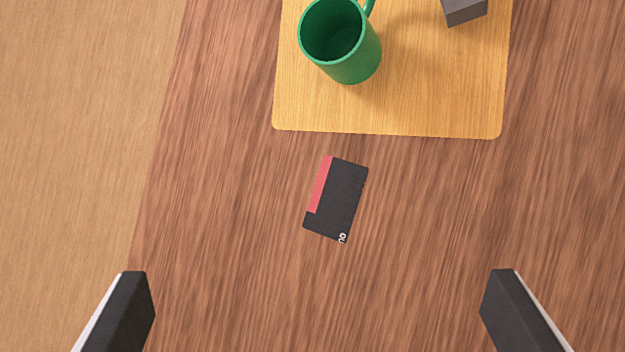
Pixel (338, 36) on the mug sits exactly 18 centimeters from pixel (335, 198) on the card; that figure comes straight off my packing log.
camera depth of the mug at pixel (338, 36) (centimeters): 47
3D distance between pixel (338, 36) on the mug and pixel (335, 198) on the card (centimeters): 18
